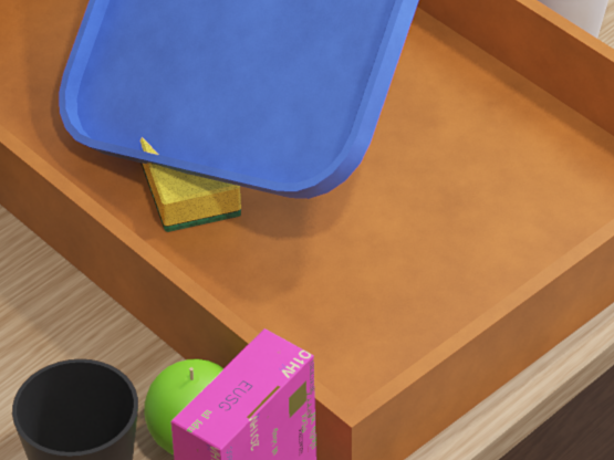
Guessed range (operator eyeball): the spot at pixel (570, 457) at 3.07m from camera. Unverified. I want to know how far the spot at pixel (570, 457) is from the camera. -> About 2.62m
